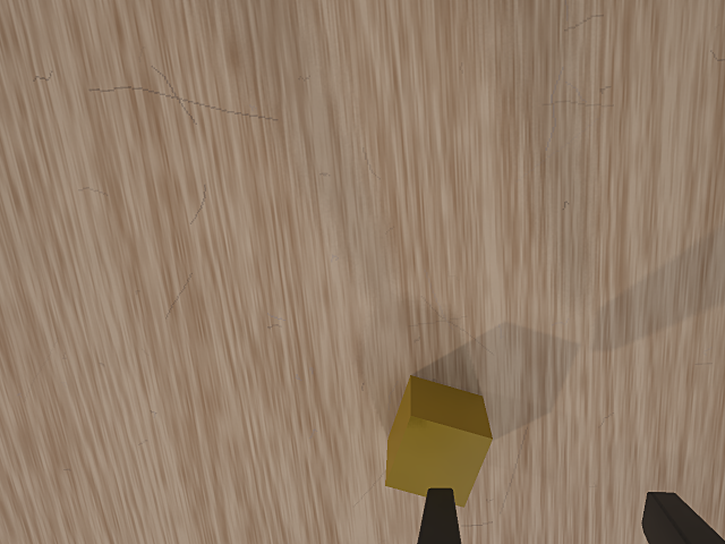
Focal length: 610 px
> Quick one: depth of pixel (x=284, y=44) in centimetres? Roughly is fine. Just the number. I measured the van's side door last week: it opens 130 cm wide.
16
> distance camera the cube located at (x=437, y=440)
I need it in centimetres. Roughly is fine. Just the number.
16
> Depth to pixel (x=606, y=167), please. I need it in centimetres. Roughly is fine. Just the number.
16
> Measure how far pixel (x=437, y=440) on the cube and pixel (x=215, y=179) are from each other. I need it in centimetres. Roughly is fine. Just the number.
9
